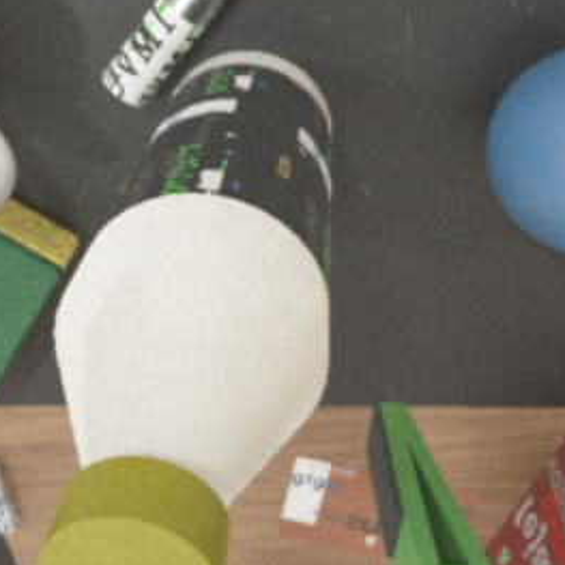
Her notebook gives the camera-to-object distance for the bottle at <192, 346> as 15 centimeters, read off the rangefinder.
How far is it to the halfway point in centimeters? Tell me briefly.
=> That comes to 7.5 cm.
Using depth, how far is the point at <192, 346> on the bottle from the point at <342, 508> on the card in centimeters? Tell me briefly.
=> 26 cm
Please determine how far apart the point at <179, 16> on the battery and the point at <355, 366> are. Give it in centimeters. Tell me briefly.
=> I get 16.5 cm.
